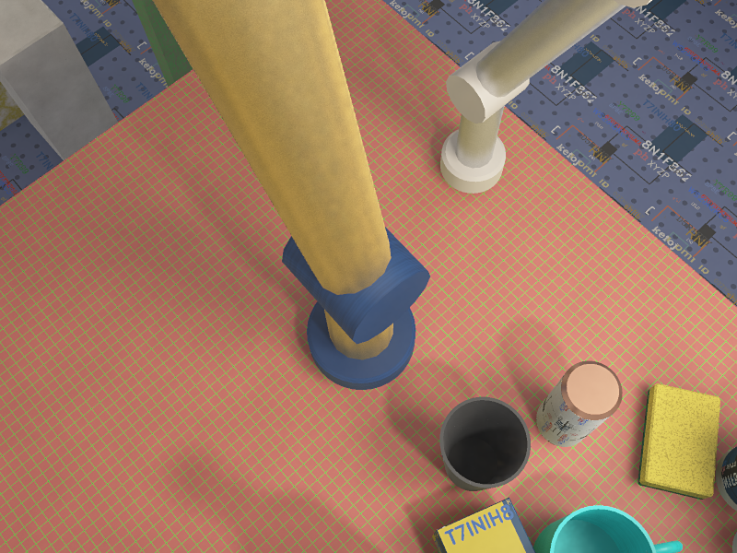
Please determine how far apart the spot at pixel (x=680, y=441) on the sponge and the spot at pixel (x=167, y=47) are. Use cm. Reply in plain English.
A straight line from the spot at pixel (x=680, y=441) on the sponge to the spot at pixel (x=167, y=47) would be 132.4 centimeters long.
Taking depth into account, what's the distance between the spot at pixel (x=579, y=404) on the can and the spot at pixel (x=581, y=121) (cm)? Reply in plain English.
A string stretched from the spot at pixel (x=579, y=404) on the can to the spot at pixel (x=581, y=121) would measure 139.2 centimeters.
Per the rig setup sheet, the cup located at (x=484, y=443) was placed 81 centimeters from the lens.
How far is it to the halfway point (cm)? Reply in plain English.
It works out to 40.5 centimeters.
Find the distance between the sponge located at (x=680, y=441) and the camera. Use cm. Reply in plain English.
The distance from the camera to the sponge located at (x=680, y=441) is 78.5 centimeters.
